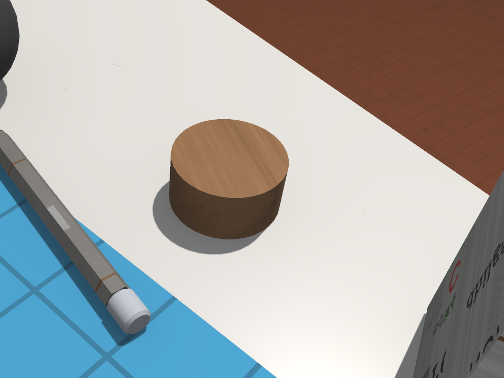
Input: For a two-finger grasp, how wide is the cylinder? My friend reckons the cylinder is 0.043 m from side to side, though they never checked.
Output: Probably around 0.041 m.
